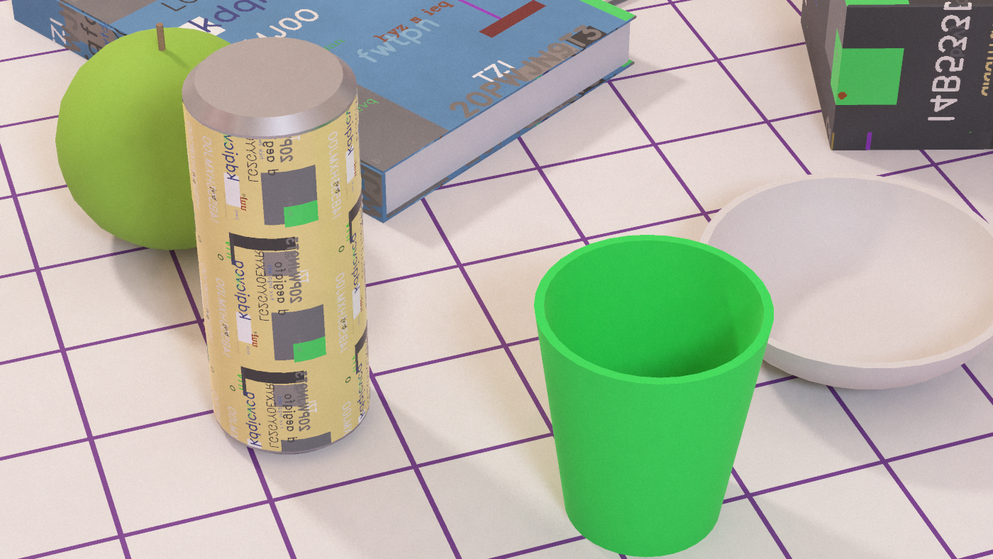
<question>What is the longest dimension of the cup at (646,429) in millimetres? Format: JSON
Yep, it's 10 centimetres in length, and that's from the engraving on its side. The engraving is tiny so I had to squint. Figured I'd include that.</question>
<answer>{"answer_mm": 100}</answer>
